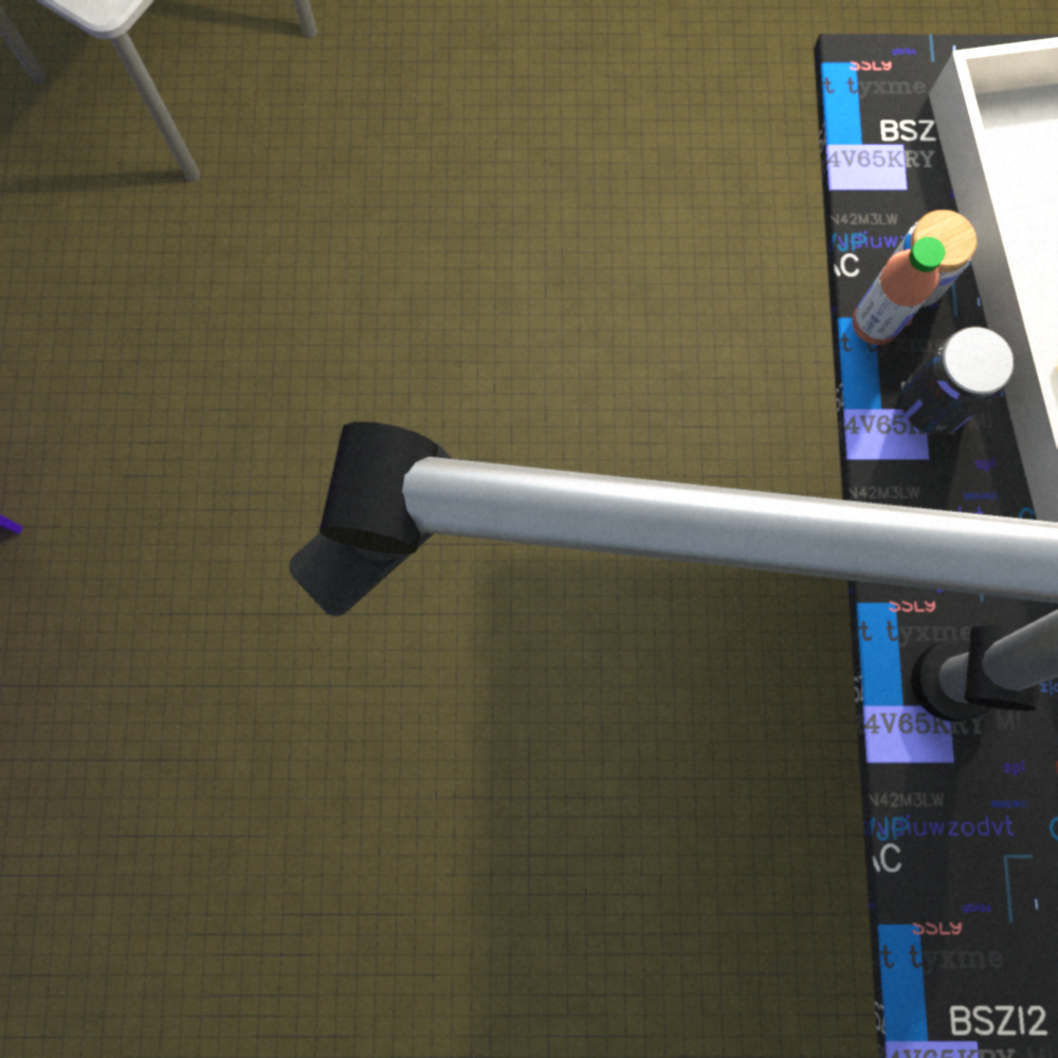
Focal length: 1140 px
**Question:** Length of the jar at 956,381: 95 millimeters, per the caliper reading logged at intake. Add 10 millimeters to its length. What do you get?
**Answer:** 105 millimeters.

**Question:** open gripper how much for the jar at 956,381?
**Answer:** 51 millimeters.

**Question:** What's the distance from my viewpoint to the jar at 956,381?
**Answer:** 800 millimeters.

